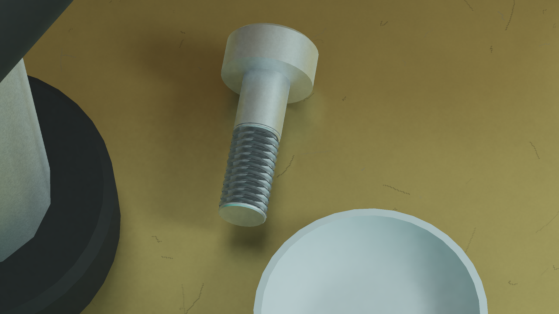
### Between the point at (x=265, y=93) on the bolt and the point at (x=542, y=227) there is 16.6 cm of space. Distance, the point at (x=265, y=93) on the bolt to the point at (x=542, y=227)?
16.6 cm

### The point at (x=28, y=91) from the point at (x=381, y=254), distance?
around 22 cm

